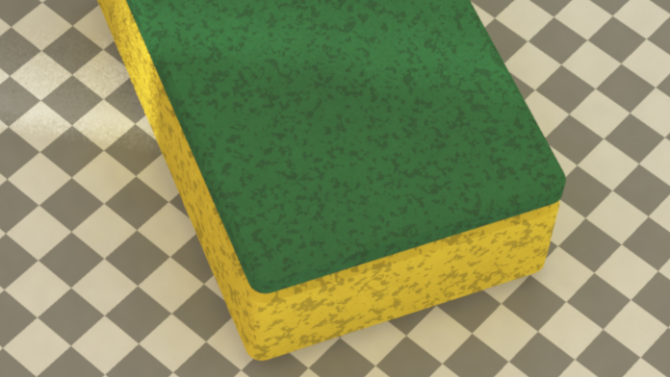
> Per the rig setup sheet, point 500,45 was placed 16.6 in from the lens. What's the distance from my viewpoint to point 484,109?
14.8 in
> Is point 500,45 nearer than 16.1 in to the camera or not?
nope
